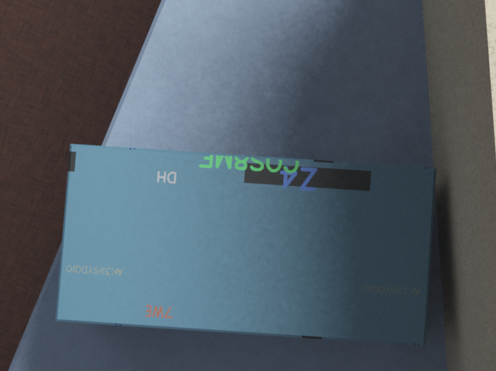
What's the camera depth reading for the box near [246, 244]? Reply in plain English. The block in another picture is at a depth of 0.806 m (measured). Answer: The distance between the lens and the box near [246, 244] is 0.502 m.
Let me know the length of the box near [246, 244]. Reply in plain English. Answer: The overall length of the box near [246, 244] works out to 0.132 m.
